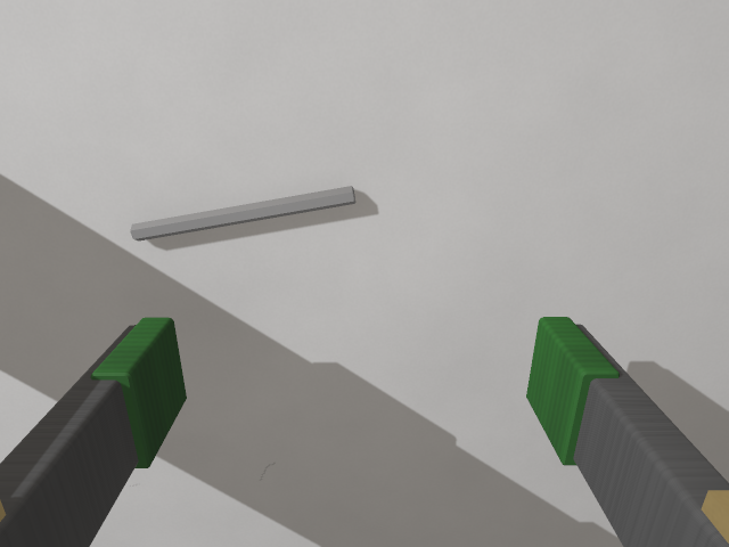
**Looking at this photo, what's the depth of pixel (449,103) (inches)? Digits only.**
4.9

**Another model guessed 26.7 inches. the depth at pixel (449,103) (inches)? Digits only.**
4.9

